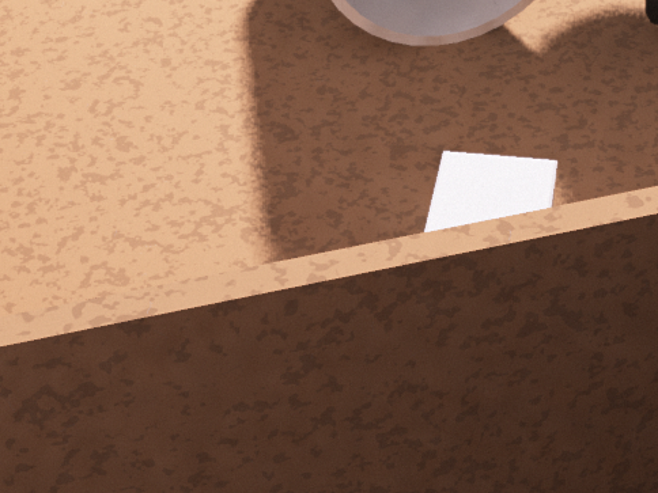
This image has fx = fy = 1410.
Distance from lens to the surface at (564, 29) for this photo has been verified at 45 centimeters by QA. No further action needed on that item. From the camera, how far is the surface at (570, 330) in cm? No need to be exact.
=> 26
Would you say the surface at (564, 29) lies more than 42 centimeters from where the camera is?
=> yes
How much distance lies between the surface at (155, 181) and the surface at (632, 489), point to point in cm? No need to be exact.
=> 17
